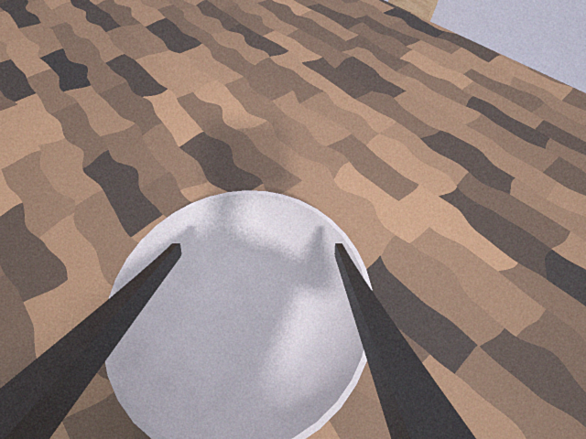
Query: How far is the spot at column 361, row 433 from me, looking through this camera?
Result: 16.7 cm
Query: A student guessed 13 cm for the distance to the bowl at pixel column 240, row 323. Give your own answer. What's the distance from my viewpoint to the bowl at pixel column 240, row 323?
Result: 19.4 cm
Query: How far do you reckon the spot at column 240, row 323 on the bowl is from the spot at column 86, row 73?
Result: 34.8 cm
